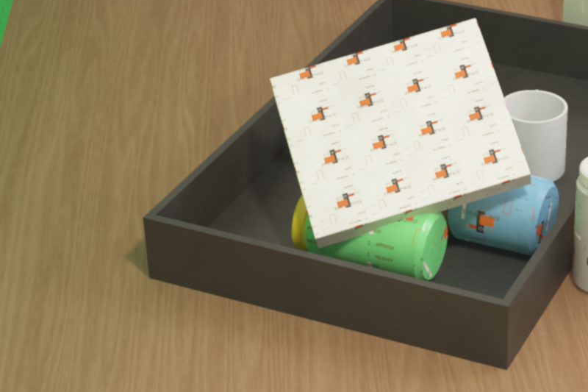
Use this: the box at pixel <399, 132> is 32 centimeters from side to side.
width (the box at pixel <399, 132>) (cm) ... 32
